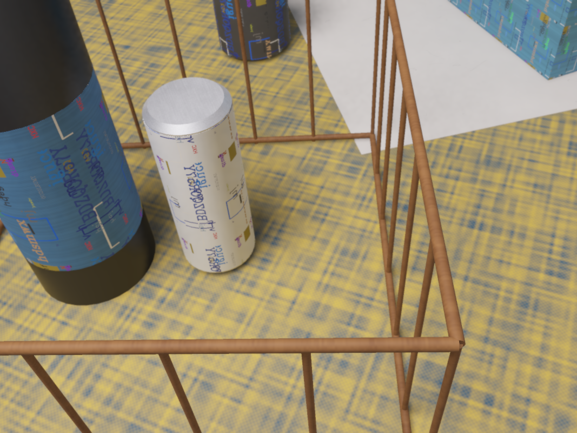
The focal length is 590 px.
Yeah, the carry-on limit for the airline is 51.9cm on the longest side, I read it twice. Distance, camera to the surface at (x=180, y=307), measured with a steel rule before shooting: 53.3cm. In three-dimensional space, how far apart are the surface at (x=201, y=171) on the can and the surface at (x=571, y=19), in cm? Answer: The vector from the surface at (x=201, y=171) on the can to the surface at (x=571, y=19) has a length of 46.5cm.
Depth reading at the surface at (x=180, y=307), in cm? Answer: In camera coordinates, the surface at (x=180, y=307) has a depth of 53.3cm.
